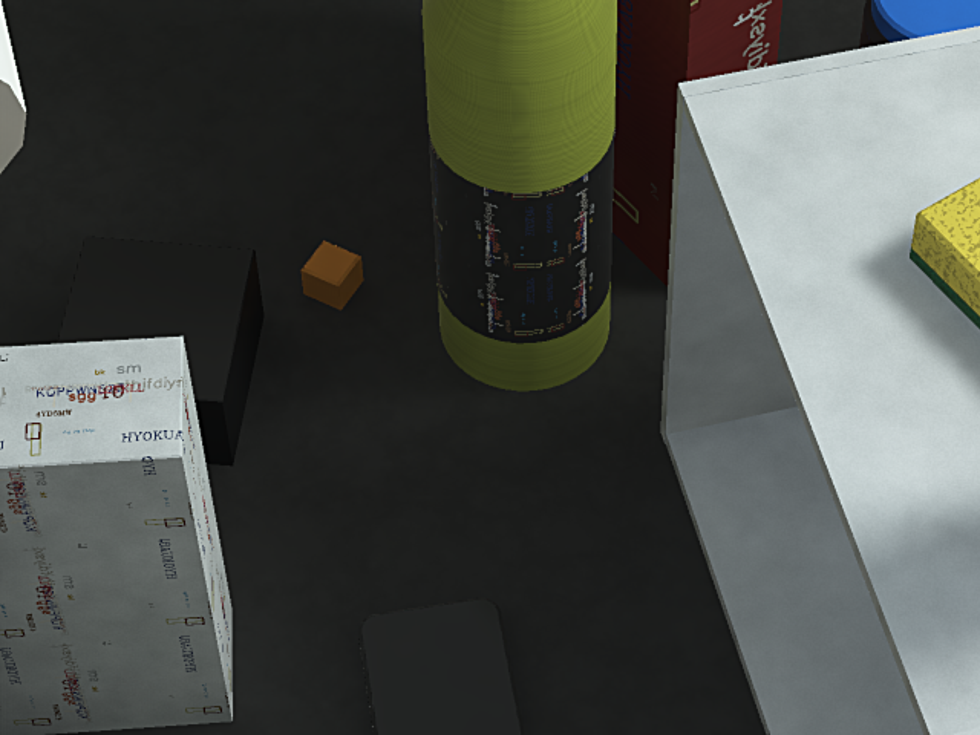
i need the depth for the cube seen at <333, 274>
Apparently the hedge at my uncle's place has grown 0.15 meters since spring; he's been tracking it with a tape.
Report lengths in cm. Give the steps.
Physical size ≈ 2.9 cm
Endpoints: (307, 264), (358, 286)
Apparent size = sqrt((358 - 307)^2 + (286 - 264)^2) = 56 px
Focal length ≈ 2760 px
Distance from the camera = focal length * physical size / apparent size = 2760 * 2.9 / 56 = 142.9 cm
